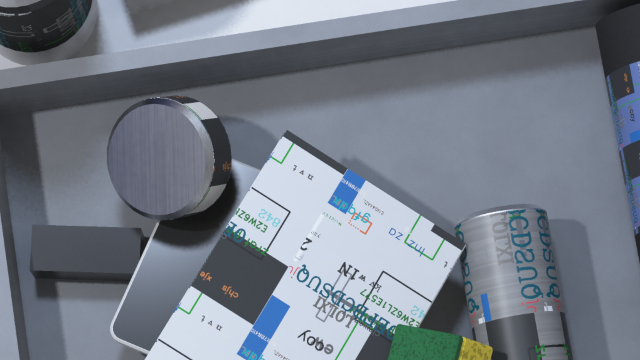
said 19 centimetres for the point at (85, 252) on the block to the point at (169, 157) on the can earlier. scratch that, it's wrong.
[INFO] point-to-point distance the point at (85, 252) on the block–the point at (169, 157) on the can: 10 centimetres
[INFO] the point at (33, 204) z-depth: 176 centimetres
